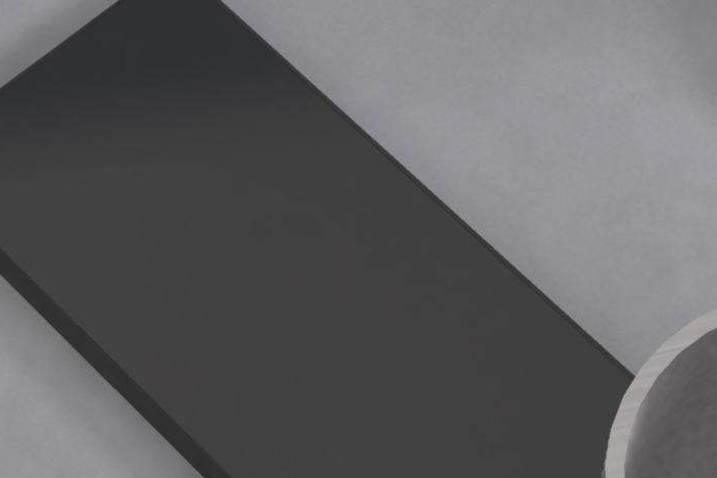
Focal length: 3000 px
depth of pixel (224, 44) 629 mm
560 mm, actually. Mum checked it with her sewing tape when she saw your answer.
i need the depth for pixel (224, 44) 560 mm
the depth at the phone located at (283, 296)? 533 mm
